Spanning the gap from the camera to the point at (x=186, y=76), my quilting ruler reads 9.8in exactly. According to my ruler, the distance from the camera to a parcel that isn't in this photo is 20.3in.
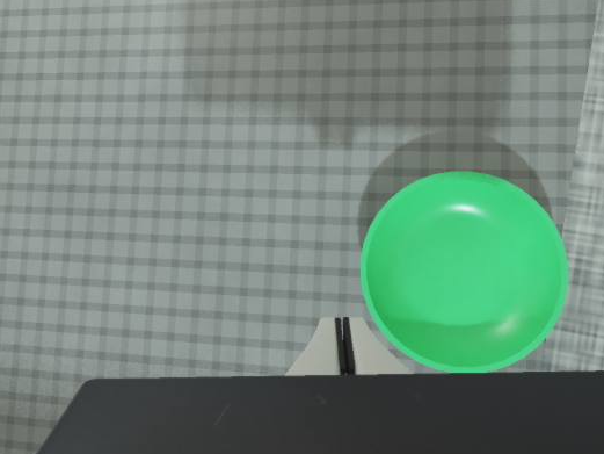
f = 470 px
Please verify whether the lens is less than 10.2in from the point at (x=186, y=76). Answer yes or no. yes
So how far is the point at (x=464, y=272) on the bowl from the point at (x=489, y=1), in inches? 5.2in
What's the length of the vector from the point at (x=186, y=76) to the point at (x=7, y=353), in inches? 7in
